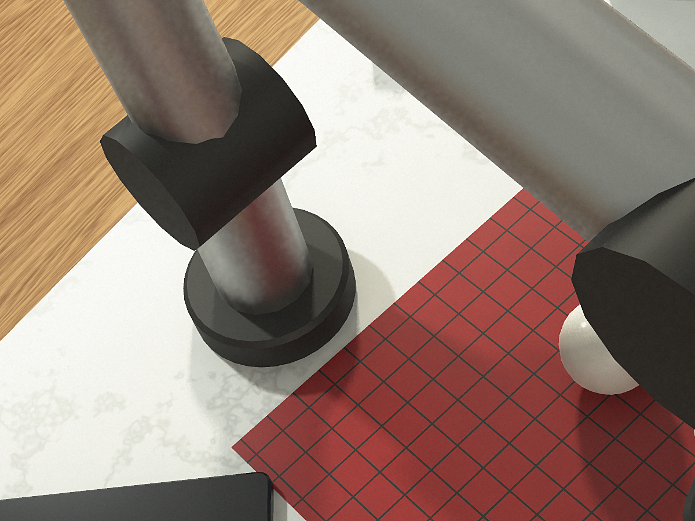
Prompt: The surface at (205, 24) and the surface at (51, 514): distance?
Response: 37.9 centimeters.

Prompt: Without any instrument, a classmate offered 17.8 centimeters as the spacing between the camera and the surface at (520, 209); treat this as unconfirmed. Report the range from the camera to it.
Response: 114.9 centimeters.

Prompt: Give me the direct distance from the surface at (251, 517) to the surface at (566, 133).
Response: 55.8 centimeters.

